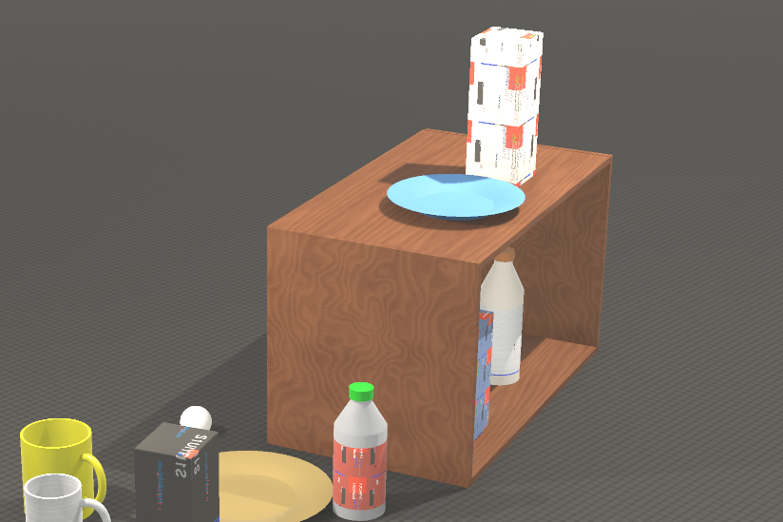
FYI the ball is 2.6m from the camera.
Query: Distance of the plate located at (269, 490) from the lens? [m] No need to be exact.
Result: 2.5m
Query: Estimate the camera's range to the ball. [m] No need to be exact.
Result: 2.6m
